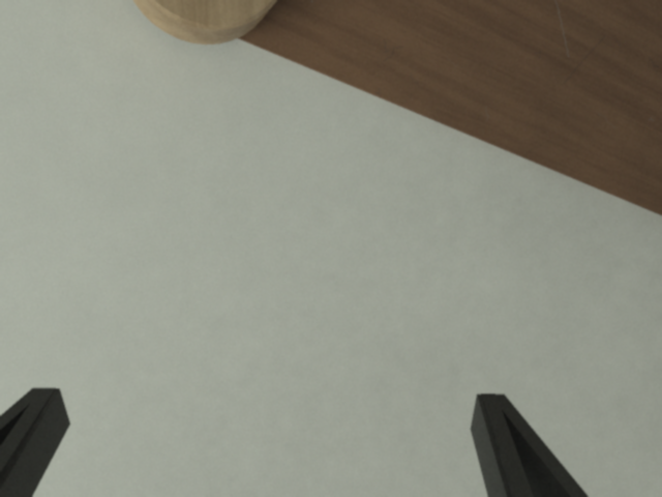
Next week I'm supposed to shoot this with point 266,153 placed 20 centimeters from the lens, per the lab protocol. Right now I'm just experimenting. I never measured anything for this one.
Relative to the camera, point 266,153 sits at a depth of 22 centimeters.
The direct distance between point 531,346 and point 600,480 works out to 9 centimeters.
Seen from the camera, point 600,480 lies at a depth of 29 centimeters.
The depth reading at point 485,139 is 24 centimeters.
